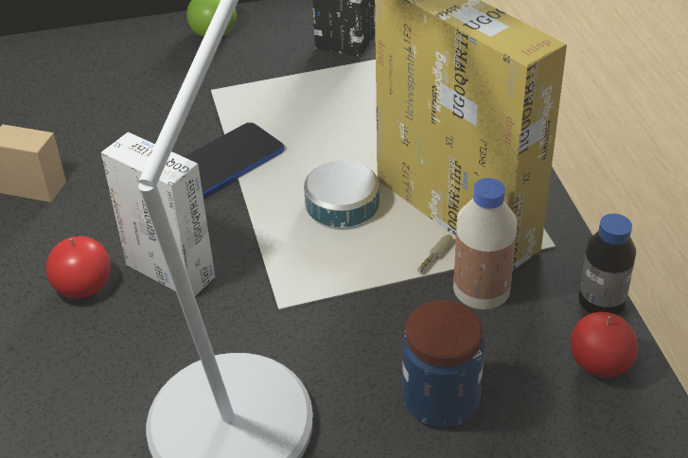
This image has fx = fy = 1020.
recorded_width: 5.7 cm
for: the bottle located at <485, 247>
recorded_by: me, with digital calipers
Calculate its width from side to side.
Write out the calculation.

Physical size = 5.7 cm (given)
No estimate is needed, so the answer is 5.7 cm.
